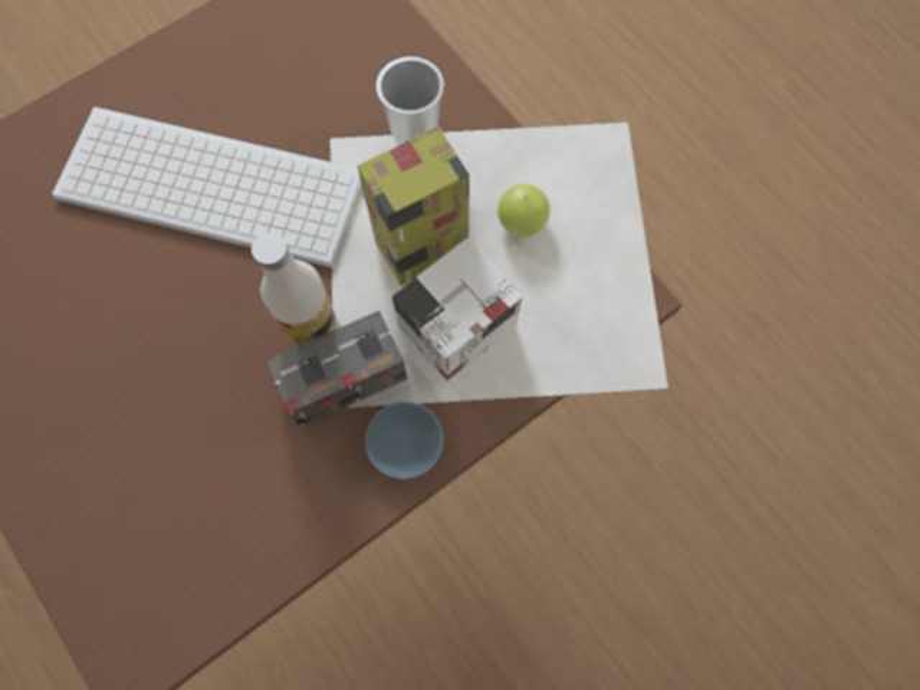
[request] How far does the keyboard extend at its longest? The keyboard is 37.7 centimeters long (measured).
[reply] You said it's 37.7 centimeters.
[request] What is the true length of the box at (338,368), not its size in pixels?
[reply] 13.6 centimeters end to end.
